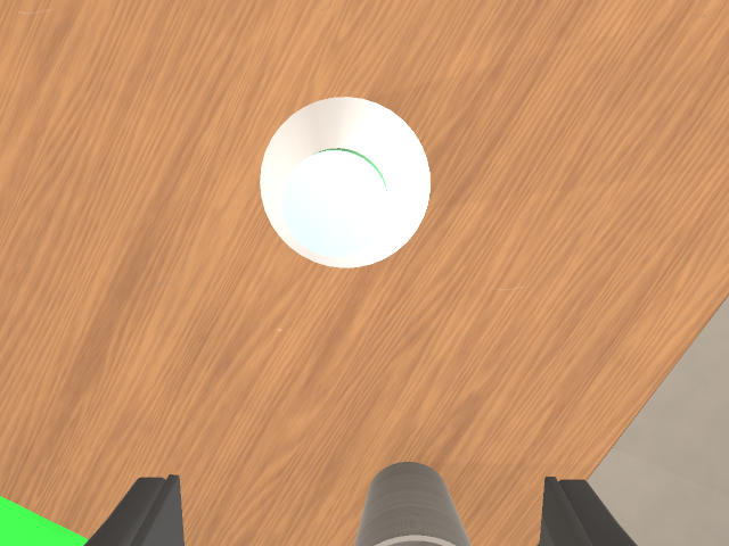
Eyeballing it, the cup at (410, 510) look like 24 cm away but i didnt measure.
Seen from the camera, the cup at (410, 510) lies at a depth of 32 cm.
